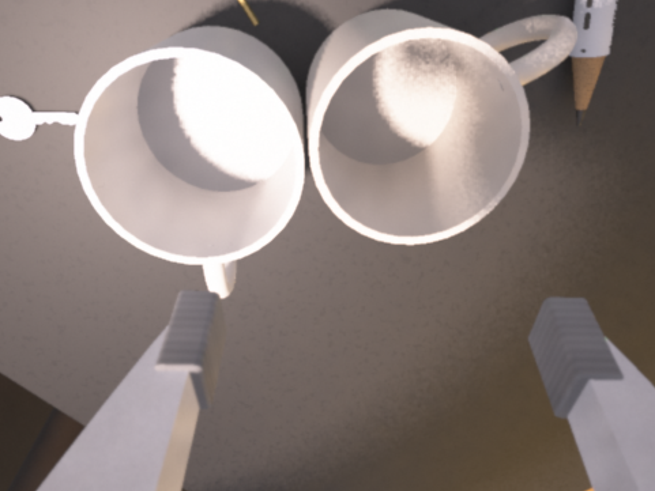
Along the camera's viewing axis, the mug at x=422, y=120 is 28 cm out.
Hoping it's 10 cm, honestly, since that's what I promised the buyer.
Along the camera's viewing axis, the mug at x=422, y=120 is 28 cm out.
